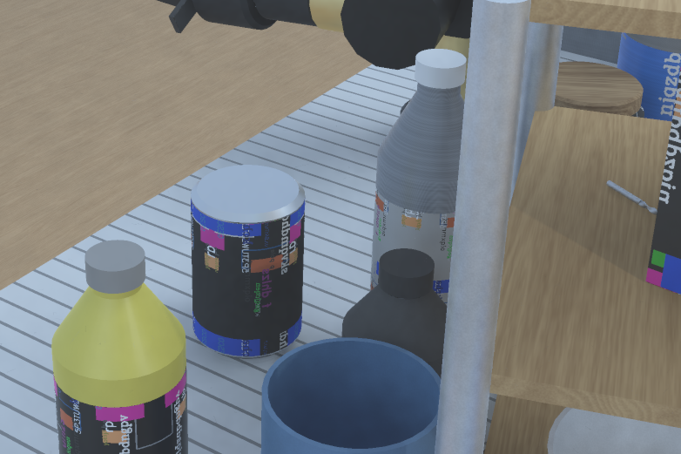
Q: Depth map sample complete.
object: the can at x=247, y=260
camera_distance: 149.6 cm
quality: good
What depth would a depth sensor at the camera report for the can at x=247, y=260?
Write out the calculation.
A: Depth ≈ 149.6 cm (as stated)
Answer: 149.6 cm
